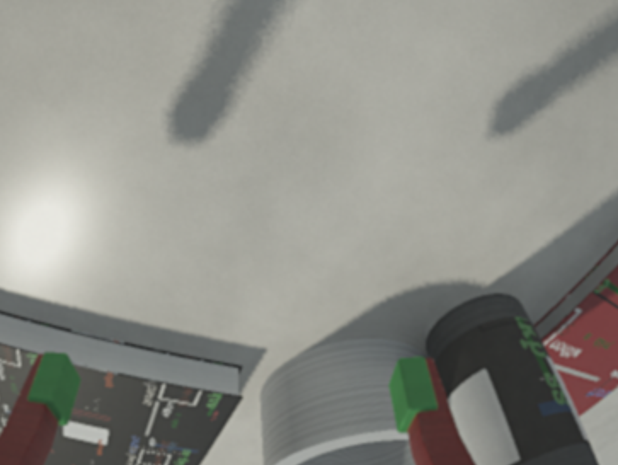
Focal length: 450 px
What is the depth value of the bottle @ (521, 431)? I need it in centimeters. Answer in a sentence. The bottle @ (521, 431) has a depth from the camera of 14.2 centimetres.
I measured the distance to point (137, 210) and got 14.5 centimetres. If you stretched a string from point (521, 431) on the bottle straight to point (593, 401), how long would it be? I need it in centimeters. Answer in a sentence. As the crow flies, point (521, 431) on the bottle to point (593, 401) is 19.8 centimetres.
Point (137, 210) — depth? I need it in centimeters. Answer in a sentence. The distance between the lens and point (137, 210) is 14.5 centimetres.
